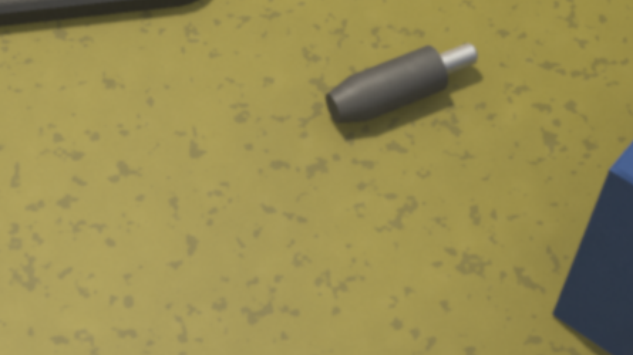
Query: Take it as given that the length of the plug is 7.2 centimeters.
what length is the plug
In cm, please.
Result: 7.2 centimeters
